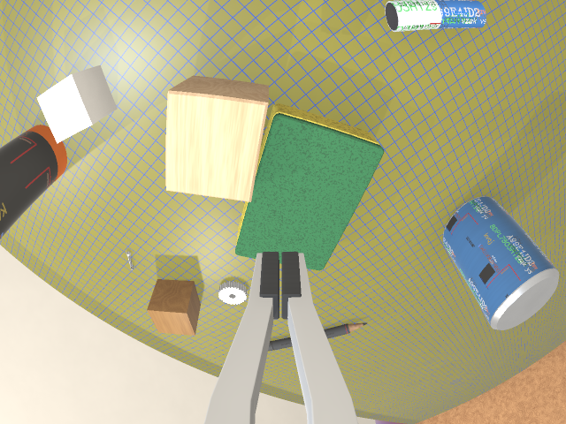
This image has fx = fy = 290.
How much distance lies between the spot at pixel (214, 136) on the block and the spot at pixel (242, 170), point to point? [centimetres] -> 2.4cm
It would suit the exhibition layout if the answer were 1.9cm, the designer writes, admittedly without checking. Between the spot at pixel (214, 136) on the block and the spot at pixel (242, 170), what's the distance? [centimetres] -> 2.4cm
